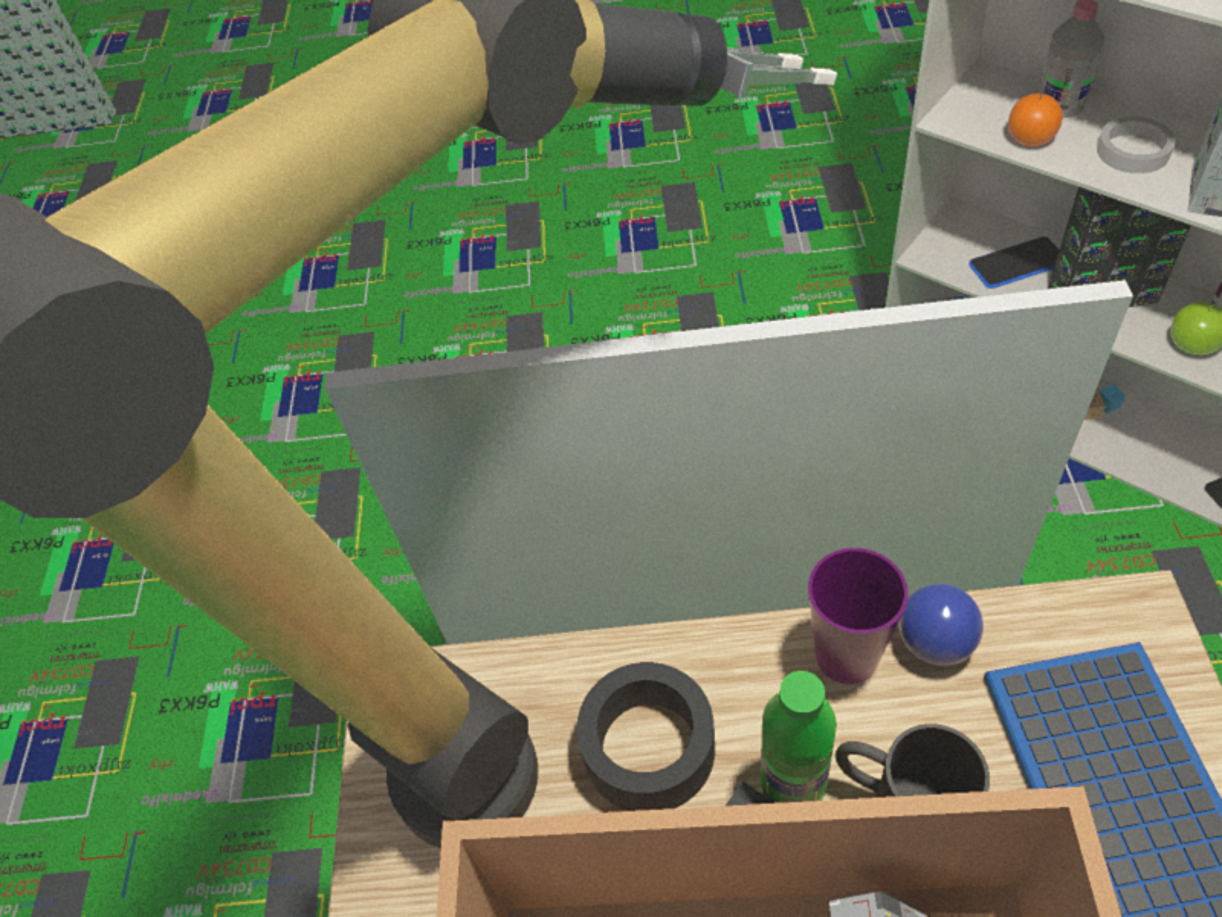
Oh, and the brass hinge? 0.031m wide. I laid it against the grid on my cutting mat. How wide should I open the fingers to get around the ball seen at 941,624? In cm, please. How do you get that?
Distance ≈ 86.2 cm
Edges: (905, 611), (981, 638)
Size in pixels = √((981 - 905)² + (638 - 611)²) = 81 px
Focal length ≈ 1070 px
Real size = distance × size in pixels / focal length = 86.2 × 81 / 1070 = 6.5 cm
